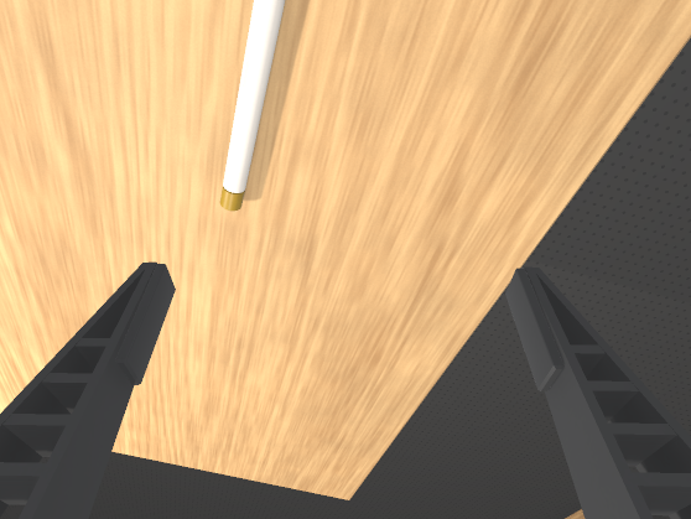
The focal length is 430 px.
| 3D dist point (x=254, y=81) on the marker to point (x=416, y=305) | 16.5 cm |
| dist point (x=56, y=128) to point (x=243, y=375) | 21.6 cm |
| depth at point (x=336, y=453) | 42 cm |
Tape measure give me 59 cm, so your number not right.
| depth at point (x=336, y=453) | 59 cm |
